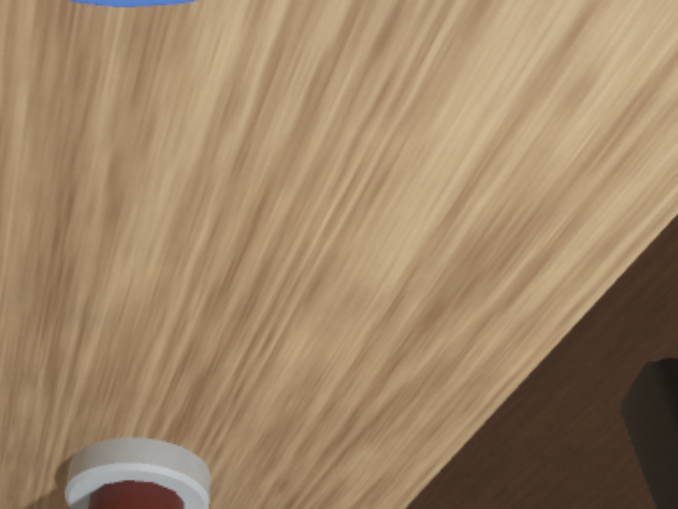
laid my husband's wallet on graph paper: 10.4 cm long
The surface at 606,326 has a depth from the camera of 190.3 cm.
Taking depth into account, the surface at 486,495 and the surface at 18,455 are 212.3 cm apart.
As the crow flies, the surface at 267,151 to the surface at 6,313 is 16.6 cm.
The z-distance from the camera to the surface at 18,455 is 49.1 cm.
